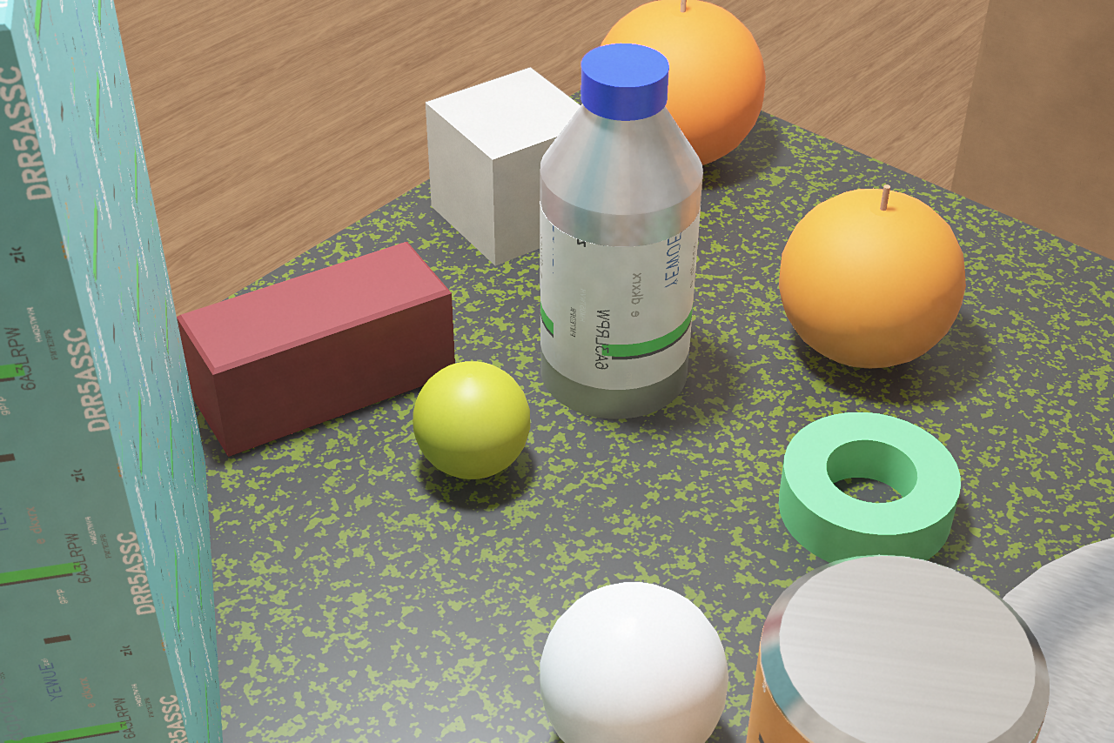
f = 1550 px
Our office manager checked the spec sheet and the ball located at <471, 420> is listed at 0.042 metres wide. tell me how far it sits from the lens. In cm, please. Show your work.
Actual span ~ 4.2 cm (given)
Endpoints: (430, 461), (513, 378)
Span in pixels = sqrt((513 - 430)**2 + (461 - 378)**2) = 117 px
Distance = focal length * actual span / span in pixels = 1550 * 4.2 / 117 = 55.6 cm
